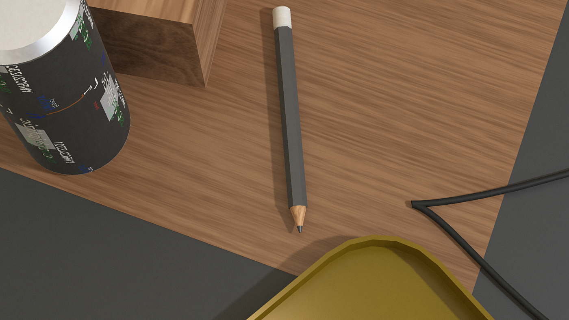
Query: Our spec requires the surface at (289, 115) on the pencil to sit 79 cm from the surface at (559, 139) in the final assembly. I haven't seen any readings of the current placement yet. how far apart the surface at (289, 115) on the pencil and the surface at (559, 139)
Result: 13.2 cm
